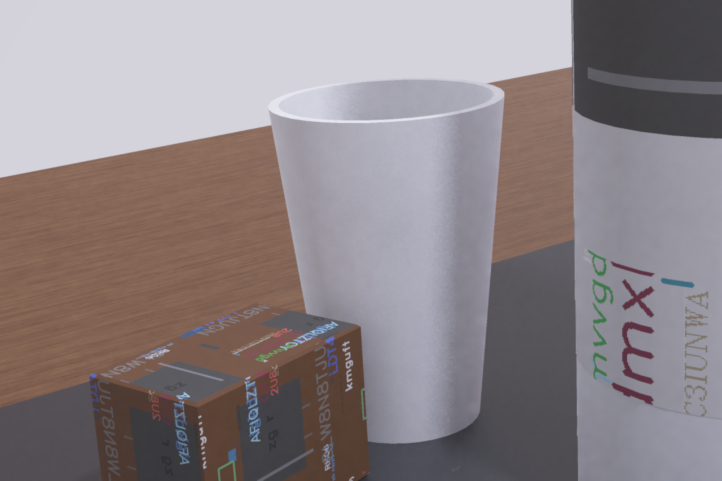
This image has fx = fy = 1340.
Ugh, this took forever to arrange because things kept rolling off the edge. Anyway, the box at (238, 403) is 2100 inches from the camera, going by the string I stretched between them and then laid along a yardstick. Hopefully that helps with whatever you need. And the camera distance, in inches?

That 2100 inches doesn't fit this picture. I'd estimate 12.9 inches.

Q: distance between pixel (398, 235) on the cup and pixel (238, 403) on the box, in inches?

2.8 inches.

